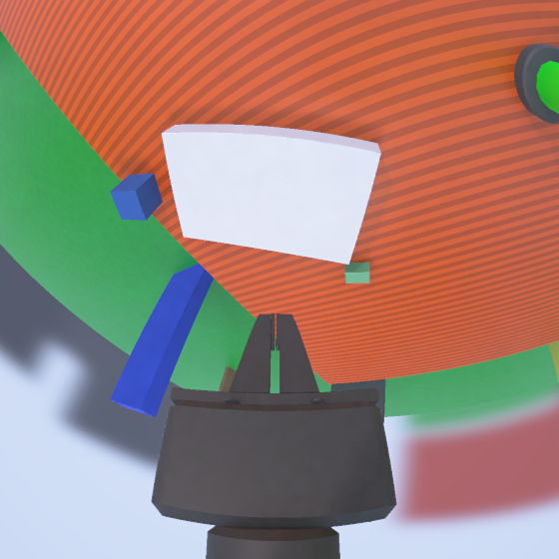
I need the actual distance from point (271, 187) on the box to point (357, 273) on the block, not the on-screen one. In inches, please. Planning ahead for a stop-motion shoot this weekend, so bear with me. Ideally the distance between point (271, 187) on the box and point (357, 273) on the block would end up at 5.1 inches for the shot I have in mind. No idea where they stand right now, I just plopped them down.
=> 6.9 inches or so.
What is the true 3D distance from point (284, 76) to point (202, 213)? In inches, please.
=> Looks like 7.8 inches.
